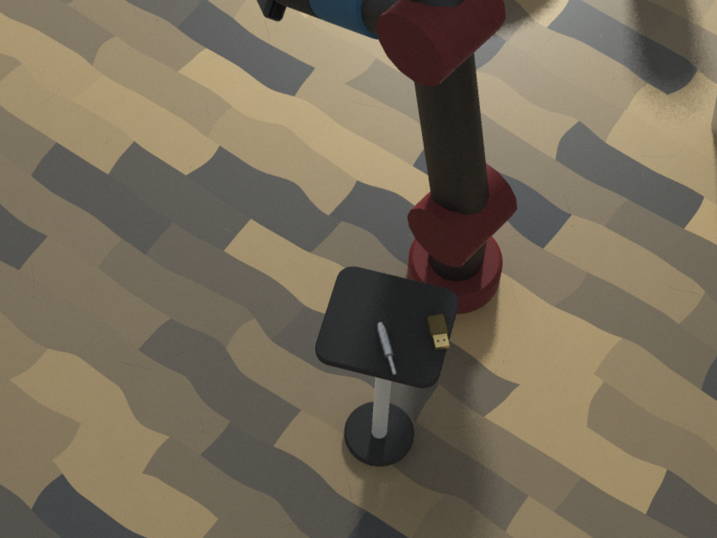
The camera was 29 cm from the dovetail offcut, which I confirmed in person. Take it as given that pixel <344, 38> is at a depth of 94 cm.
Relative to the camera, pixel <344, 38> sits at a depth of 94 cm.
